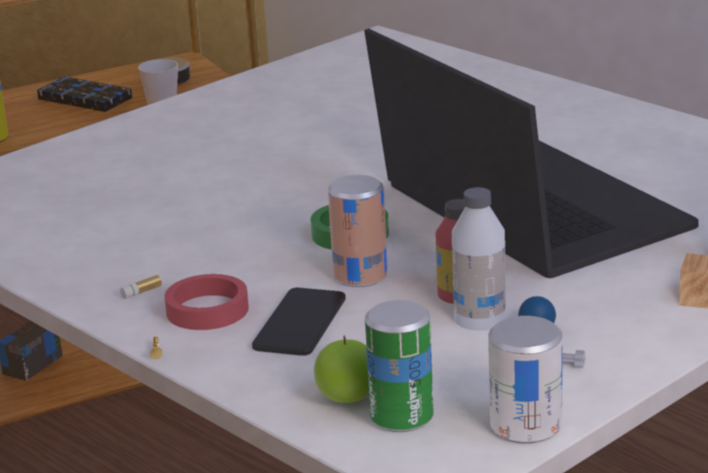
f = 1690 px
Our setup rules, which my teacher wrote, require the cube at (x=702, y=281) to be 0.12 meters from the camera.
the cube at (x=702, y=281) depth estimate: 1.92 meters
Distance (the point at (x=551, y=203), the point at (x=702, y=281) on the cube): 0.32 meters
